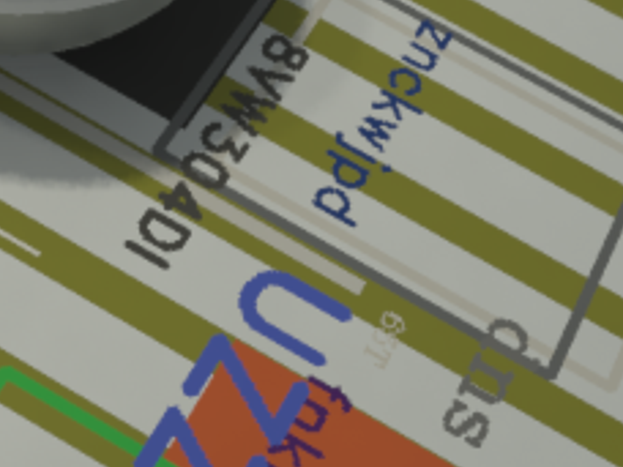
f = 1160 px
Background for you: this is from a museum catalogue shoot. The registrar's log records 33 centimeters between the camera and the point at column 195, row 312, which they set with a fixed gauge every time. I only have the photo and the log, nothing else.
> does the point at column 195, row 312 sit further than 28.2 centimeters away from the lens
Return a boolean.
True
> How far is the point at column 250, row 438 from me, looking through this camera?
31.6 centimeters from the camera.
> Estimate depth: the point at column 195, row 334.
The camera is 32.7 centimeters from the point at column 195, row 334.
